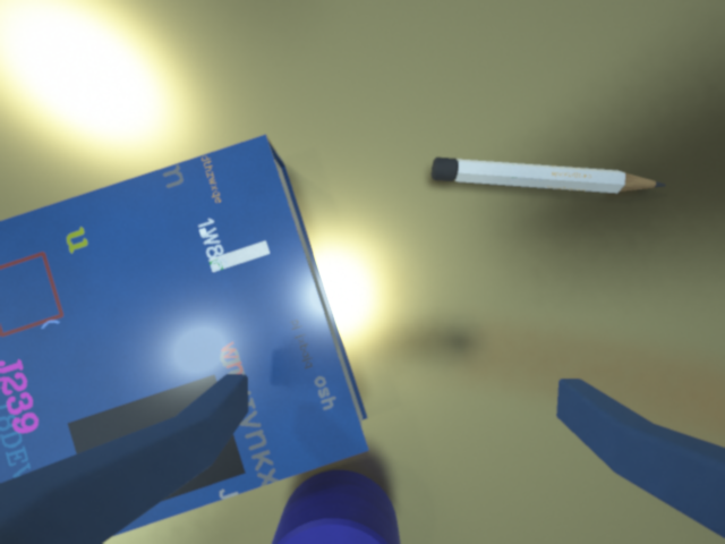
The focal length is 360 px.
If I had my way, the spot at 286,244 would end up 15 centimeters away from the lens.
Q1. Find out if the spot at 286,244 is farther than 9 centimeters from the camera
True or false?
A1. true

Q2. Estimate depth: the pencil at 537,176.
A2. Maybe 15 centimeters.

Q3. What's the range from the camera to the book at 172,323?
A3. About 13 centimeters from the camera.

